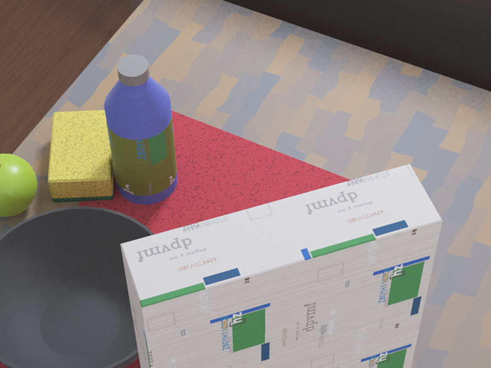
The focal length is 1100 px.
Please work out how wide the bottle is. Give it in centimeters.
Roughly 6.3 cm.
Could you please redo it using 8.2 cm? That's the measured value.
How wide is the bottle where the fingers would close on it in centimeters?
8.2 cm wide.
